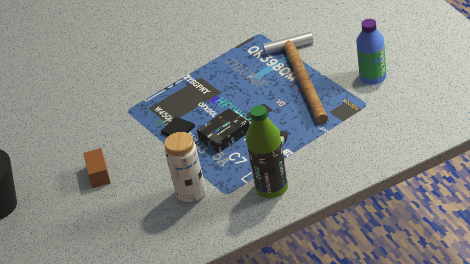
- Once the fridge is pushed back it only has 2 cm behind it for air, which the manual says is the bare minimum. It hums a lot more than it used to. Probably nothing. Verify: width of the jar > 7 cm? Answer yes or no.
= No
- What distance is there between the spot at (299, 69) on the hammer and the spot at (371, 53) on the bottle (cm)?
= 17
